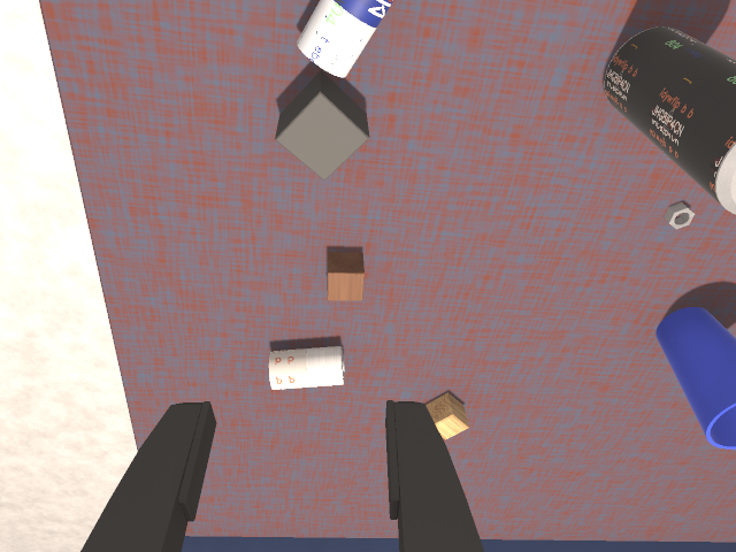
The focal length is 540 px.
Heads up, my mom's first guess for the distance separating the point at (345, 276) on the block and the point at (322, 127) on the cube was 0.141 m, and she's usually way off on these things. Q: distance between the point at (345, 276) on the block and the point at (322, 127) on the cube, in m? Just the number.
0.12
